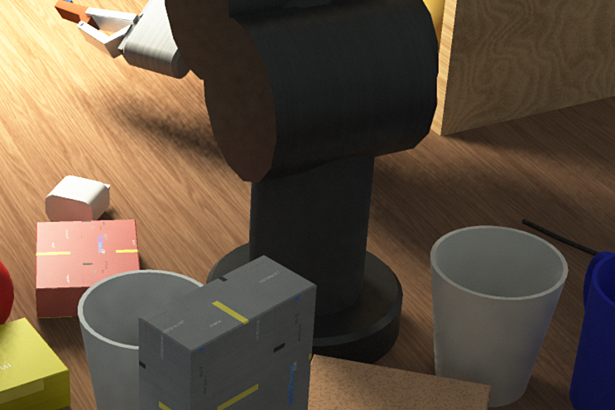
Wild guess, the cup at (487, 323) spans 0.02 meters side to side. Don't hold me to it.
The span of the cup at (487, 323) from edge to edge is 0.08 meters.
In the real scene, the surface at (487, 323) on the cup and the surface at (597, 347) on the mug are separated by 0.07 meters, point to point.
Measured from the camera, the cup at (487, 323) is 0.95 meters away.
